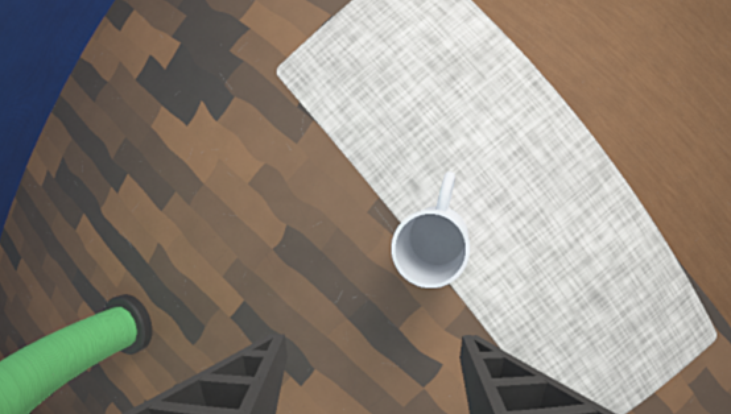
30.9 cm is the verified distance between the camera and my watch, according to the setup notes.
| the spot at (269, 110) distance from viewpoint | 52.2 cm |
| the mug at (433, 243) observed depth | 48 cm |
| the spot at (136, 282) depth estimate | 57.8 cm |
